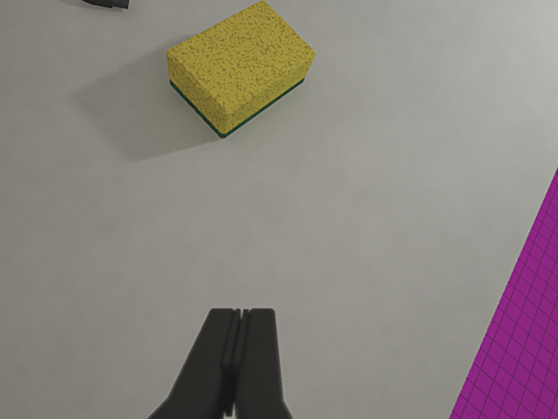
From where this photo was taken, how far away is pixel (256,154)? 24 centimetres
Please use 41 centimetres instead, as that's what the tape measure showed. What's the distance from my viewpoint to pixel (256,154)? 41 centimetres
